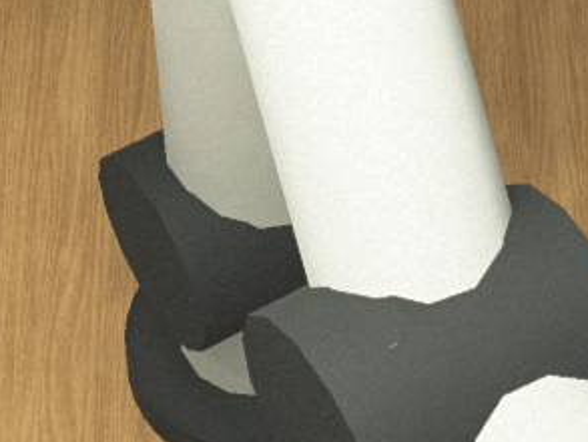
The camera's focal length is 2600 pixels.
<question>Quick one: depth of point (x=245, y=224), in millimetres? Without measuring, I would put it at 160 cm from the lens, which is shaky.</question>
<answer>Roughly 1229 mm.</answer>
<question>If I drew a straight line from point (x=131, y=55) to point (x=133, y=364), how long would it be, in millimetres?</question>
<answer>~234 mm</answer>
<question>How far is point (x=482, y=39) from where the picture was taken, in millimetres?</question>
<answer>Somewhere near 1537 mm.</answer>
